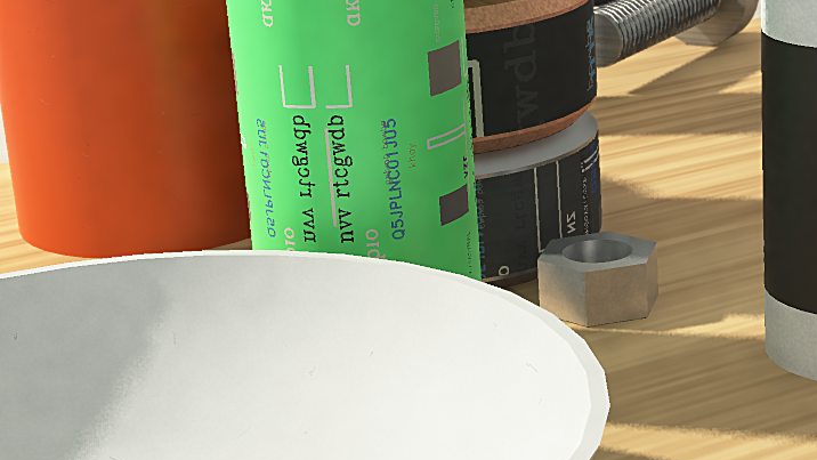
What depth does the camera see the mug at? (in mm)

about 493 millimeters

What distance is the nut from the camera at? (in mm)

about 436 millimeters

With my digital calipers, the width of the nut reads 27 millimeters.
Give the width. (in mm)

27 millimeters

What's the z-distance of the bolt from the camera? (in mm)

about 641 millimeters

